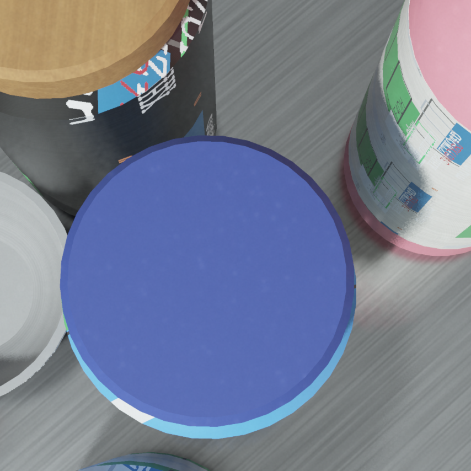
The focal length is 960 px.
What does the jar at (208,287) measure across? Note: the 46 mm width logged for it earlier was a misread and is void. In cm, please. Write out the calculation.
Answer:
Distance from the camera ≈ 21.0 cm
Opposite edges: (62, 308), (353, 265)
Apparent span = √((353 − 62)² + (308 − 265)²) = 294 px
Physical span = distance from the camera × apparent span ÷ focal length = 21.0 × 294 ÷ 960 = 6.4 cm
